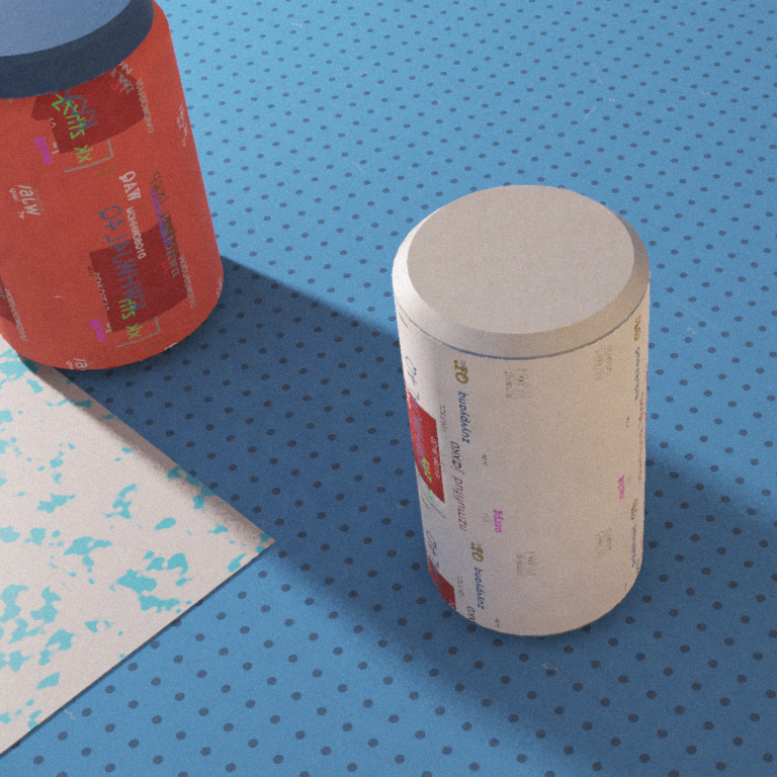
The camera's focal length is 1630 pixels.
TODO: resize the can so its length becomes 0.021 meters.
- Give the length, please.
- about 0.132 meters
